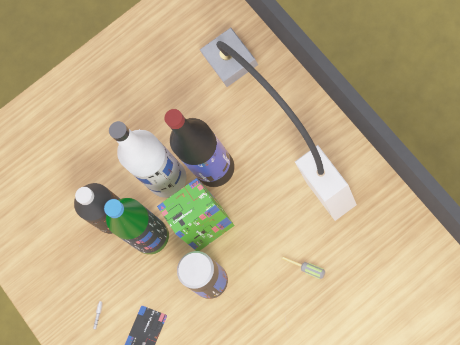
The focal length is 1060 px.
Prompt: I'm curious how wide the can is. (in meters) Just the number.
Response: 0.06

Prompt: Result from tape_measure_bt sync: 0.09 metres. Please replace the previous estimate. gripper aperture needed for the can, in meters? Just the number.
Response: 0.09

